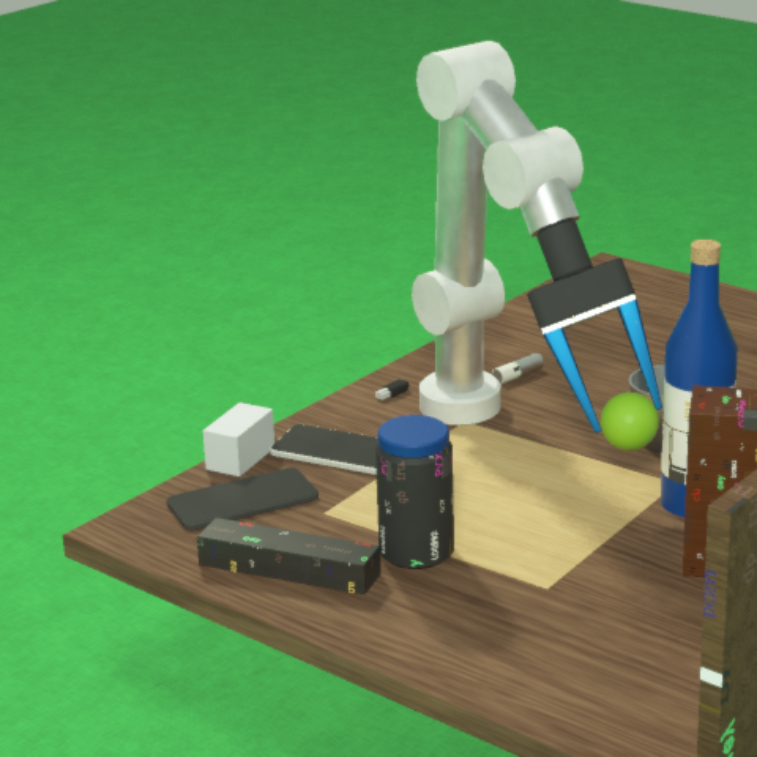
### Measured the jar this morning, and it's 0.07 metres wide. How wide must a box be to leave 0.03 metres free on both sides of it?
That would be 0.13 metres.

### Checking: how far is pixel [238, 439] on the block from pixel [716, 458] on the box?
I get 0.53 metres.

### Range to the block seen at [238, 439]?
1.99 metres from the camera.

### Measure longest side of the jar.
0.15 metres end to end.

